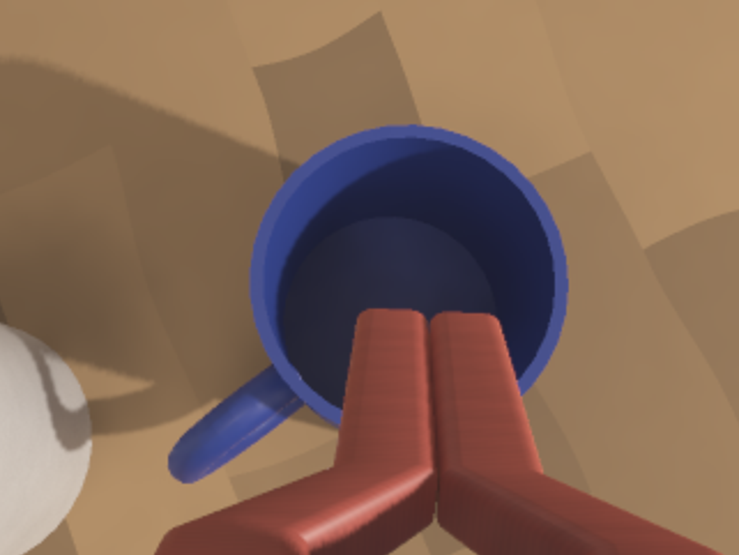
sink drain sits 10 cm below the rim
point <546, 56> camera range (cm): 36.2
